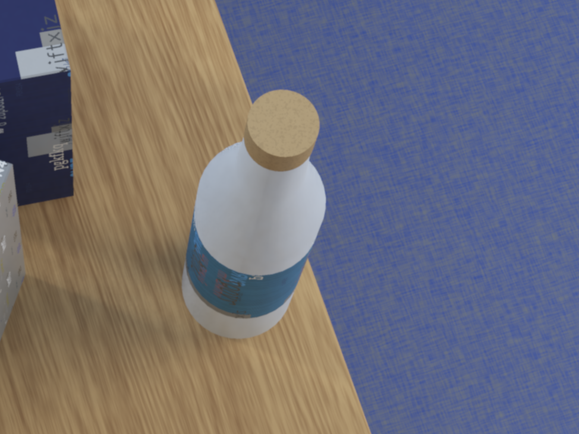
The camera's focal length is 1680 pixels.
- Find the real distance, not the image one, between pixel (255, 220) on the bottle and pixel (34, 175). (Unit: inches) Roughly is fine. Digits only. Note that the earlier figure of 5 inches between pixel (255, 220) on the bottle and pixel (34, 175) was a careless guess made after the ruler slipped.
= 7
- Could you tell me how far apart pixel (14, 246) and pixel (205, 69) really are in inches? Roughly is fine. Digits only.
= 7
